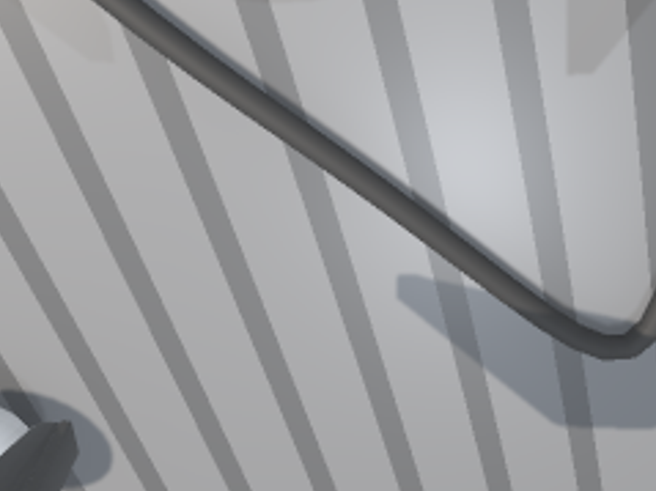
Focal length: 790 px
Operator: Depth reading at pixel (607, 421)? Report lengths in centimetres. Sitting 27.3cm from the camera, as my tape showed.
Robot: 27.3
